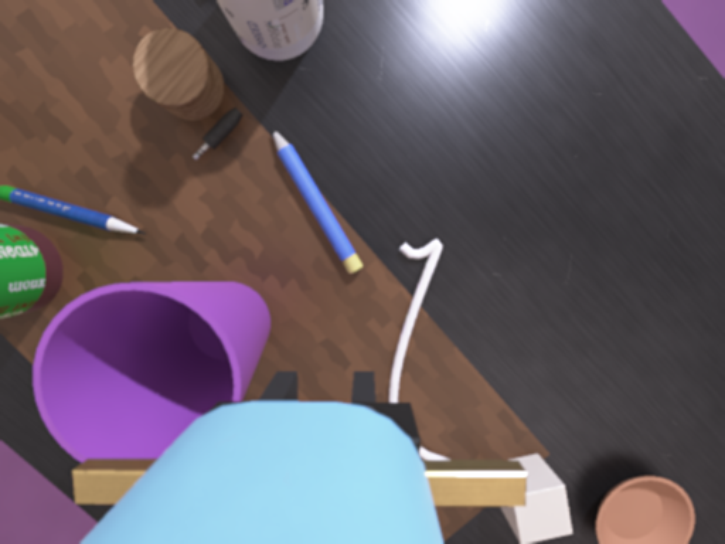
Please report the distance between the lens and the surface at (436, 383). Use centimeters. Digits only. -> 27.3
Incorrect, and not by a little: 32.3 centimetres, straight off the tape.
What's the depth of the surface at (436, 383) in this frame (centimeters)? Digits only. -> 32.3
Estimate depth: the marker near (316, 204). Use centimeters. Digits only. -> 29.2
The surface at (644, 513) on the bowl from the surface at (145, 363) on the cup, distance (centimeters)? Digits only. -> 45.9
